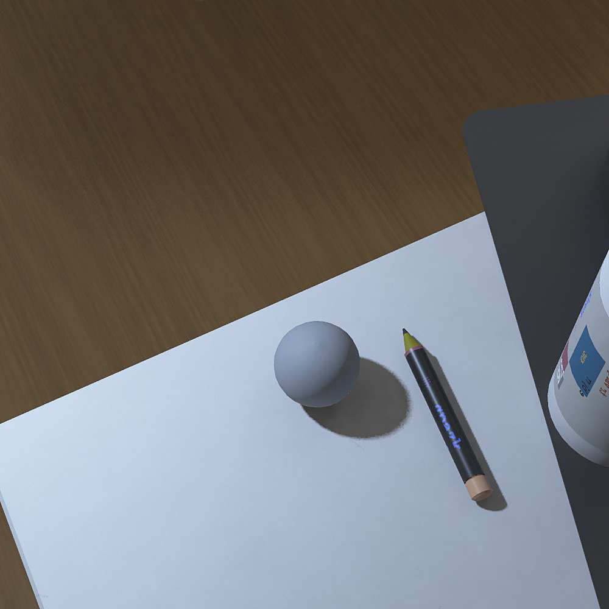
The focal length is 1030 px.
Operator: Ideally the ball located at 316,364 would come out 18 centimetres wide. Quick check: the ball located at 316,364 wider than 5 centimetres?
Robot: No.
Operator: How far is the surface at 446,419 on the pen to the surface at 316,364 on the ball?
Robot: 6.7 centimetres.
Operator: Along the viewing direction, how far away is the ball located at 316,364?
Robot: 45.4 centimetres.
